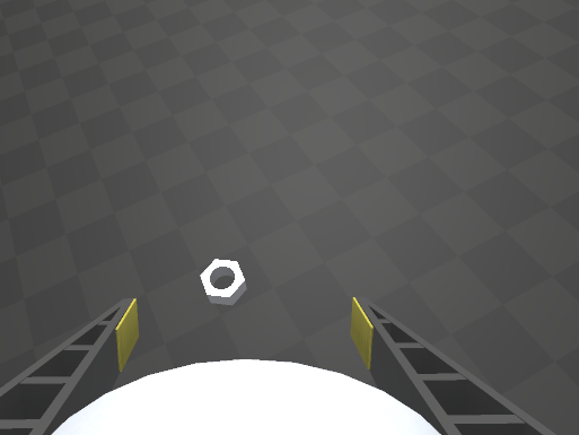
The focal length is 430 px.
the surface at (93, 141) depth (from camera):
276 mm
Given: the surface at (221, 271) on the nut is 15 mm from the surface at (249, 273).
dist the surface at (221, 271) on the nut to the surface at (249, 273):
15 mm
